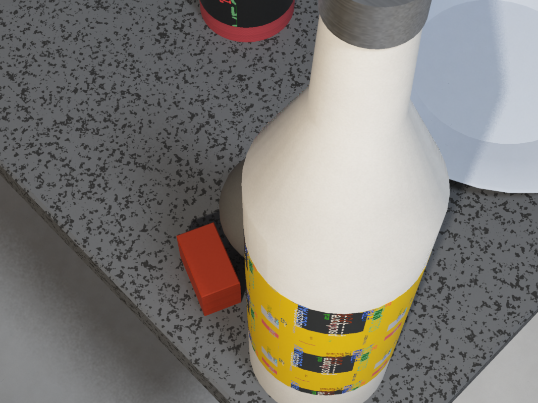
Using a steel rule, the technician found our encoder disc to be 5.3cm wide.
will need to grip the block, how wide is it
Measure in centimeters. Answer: roughly 2.4cm
